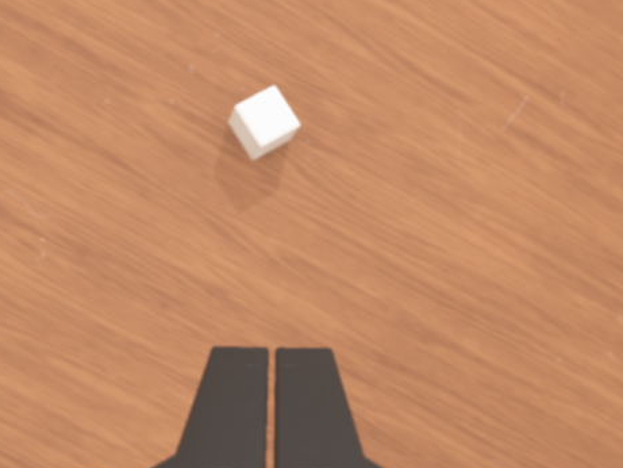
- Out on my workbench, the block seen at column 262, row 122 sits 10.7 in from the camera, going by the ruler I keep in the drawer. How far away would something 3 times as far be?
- 32.1 in
